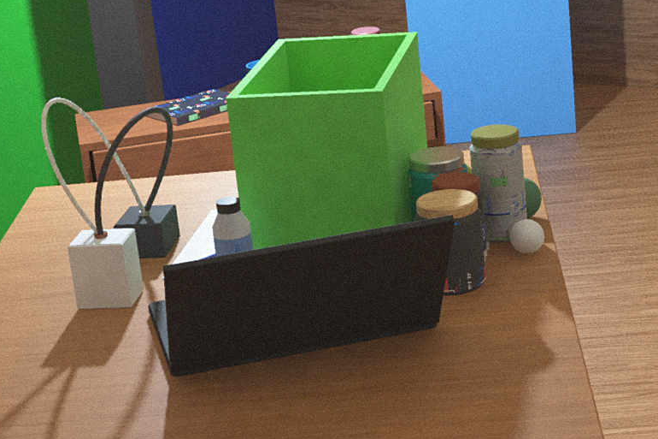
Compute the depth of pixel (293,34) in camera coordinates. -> 20.6 feet.
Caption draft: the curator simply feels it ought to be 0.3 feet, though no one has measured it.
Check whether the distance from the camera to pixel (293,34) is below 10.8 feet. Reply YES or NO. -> NO.
